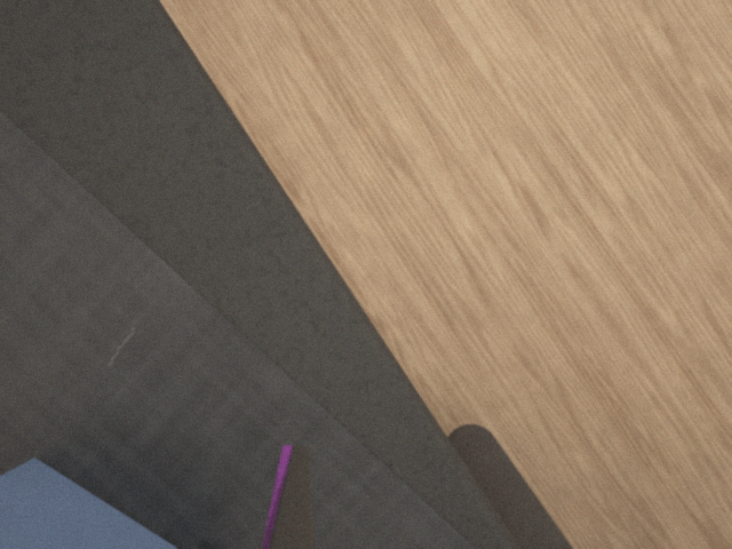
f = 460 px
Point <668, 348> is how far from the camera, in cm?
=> 74.5 cm
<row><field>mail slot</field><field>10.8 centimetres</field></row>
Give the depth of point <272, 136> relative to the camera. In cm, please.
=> 76.3 cm
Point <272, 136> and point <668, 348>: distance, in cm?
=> 73.5 cm
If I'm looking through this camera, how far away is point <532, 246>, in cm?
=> 75.1 cm
